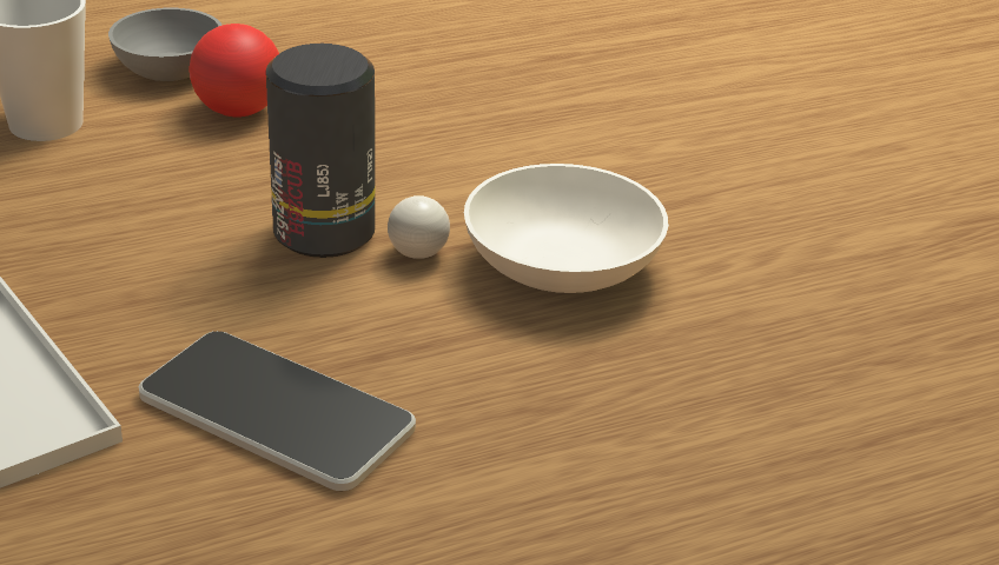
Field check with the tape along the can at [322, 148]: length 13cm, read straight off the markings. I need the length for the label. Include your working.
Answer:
Physical size ≈ 13.0 cm (given)
No estimate is needed, so the answer is 13.0 cm.
